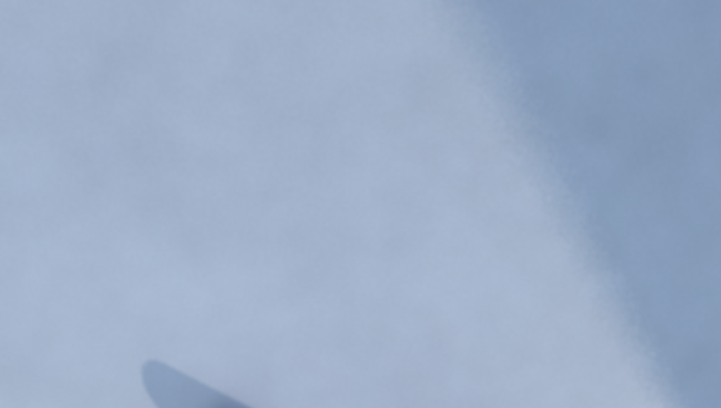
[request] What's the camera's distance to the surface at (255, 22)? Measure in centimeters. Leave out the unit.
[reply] 17.9
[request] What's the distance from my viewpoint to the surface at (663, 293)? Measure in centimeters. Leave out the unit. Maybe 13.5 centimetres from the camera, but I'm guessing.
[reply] 20.3
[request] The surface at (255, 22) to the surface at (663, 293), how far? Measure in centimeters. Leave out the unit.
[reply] 12.2
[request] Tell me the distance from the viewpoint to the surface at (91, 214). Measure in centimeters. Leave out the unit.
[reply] 19.8
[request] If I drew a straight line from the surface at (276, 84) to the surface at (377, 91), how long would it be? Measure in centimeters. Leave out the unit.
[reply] 2.3
